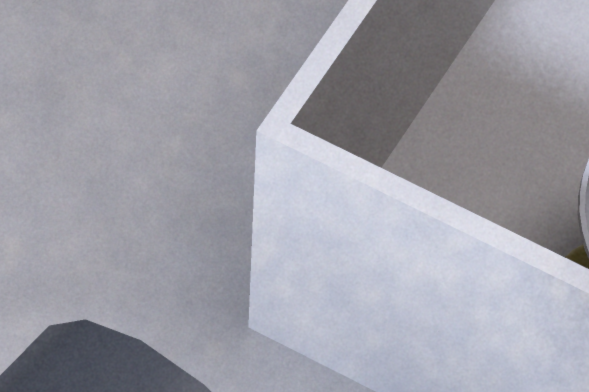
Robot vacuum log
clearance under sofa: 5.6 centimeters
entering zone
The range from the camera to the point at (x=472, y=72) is 196.2 centimeters.
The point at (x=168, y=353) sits 186.8 centimeters from the camera.
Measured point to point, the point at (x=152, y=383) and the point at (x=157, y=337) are 73.9 centimeters apart.
